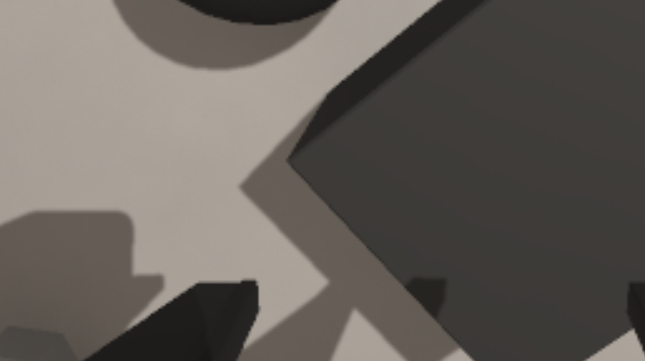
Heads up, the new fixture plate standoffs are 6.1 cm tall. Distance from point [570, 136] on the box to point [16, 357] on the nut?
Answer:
20 cm
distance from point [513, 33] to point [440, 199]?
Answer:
4.3 cm
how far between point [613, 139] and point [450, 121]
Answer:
3.8 cm
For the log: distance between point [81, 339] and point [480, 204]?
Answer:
16.9 cm
